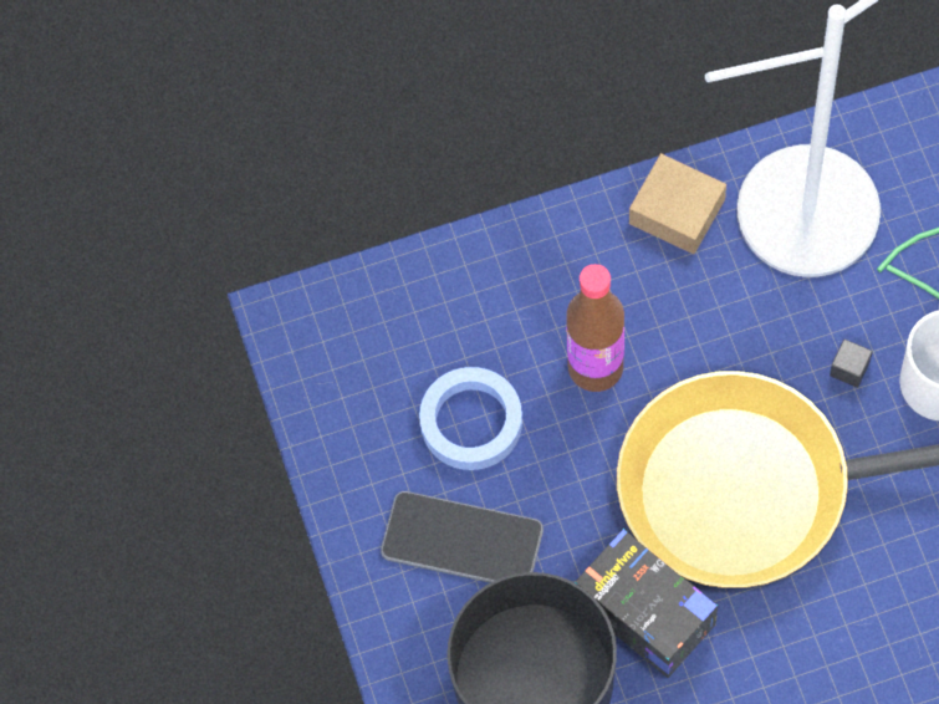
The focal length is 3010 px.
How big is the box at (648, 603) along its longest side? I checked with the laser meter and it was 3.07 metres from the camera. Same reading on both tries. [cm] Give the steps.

Distance from the camera = 307.0 cm, as given
Endpoints: (594, 560), (695, 644)
Size in pixels = √((695 − 594)² + (644 − 560)²) = 131 px
Physical size = distance from the camera × size in pixels ÷ focal length = 307.0 × 131 ÷ 3010 = 13.4 cm
